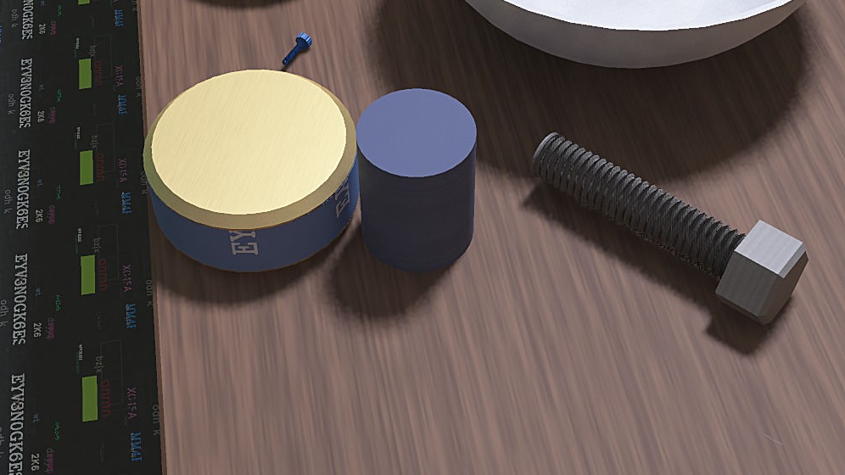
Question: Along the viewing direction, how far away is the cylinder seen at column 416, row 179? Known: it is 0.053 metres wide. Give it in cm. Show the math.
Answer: Physical span: about 5.3 cm (given)
Edges: (359, 180), (474, 180)
Apparent span = 474 - 359 = 115 px
Focal length: about 1370 px
Distance from the camera = focal length * physical span / apparent span = 1370 * 5.3 / 115 = 63.1 cm
